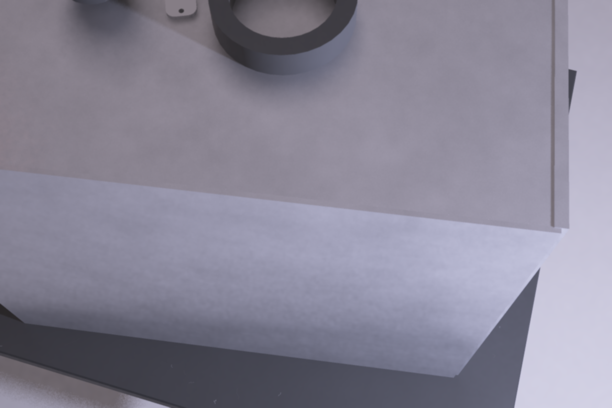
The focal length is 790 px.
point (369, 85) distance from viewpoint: 54.6 centimeters.
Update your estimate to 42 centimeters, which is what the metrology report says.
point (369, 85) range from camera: 42 centimeters.
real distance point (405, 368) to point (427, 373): 2.2 centimeters.
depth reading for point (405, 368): 68 centimeters.
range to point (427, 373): 68.7 centimeters.
